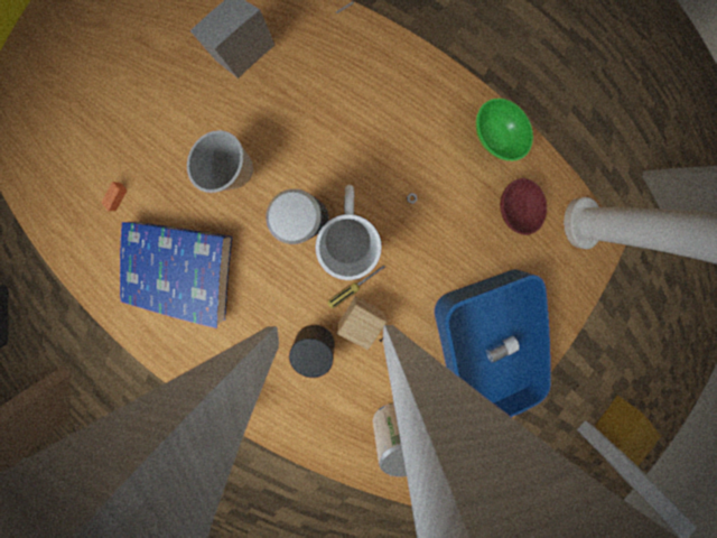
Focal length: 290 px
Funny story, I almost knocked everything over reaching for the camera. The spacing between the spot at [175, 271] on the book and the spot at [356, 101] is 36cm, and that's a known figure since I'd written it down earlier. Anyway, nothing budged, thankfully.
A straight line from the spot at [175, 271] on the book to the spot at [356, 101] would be 36cm long.
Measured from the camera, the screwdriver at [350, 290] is 40.8cm away.
